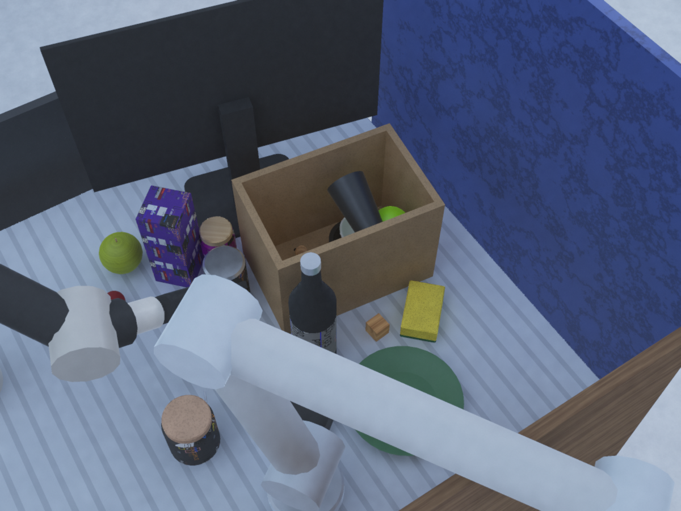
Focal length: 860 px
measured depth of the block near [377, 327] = 1511 millimeters.
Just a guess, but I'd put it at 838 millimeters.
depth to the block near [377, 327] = 1511 millimeters.
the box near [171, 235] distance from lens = 1454 millimeters.
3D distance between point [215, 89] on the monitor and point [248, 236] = 257 millimeters.
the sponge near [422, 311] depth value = 1523 millimeters.
